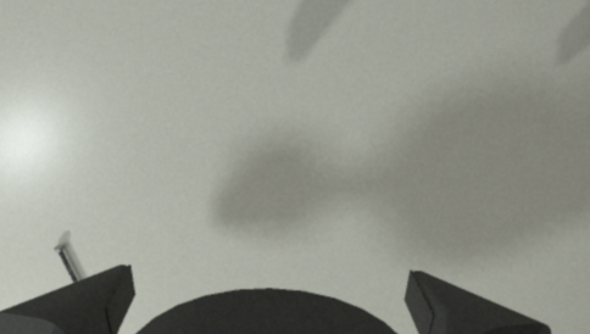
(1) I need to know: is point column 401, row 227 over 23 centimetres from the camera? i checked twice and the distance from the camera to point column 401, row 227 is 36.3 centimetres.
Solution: yes
